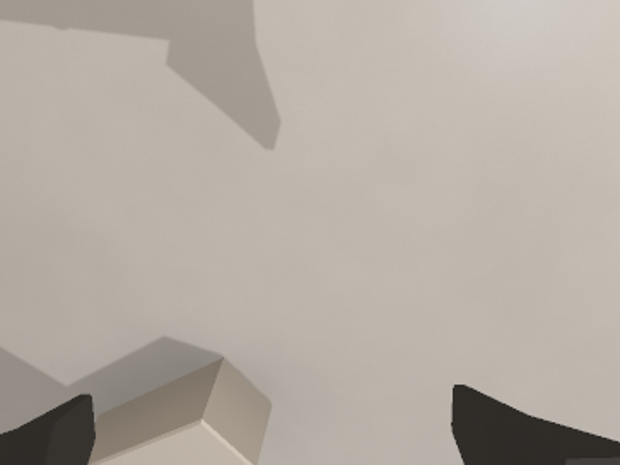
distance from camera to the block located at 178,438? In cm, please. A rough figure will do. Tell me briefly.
I'd say 24 cm.
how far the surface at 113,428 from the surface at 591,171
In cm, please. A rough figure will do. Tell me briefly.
About 21 cm.
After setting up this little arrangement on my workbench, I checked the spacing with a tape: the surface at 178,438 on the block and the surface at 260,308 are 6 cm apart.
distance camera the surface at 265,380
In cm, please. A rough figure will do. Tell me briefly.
That's 26 cm.
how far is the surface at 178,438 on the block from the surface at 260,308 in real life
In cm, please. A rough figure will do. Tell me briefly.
Straight line: 6 cm.
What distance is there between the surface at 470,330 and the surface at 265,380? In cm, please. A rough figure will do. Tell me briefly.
Straight line: 9 cm.
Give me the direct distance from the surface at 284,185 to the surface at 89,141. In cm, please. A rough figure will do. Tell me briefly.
7 cm
